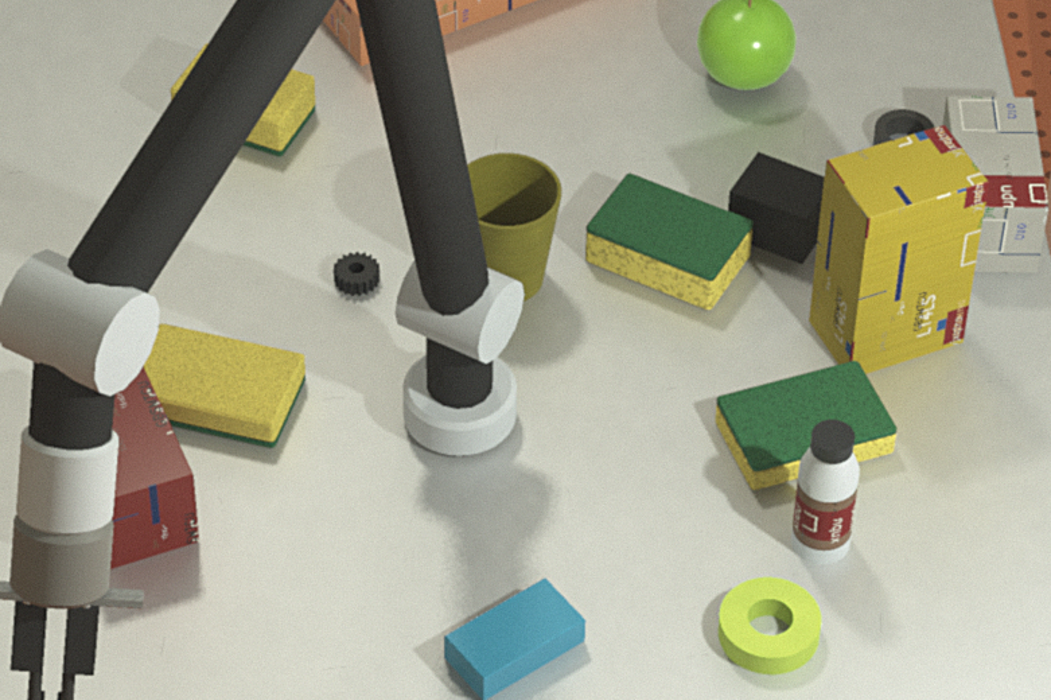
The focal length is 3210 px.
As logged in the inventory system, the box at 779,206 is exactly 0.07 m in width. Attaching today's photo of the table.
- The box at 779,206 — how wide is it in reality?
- 0.07 m.
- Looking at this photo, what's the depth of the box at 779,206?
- 2.41 m.
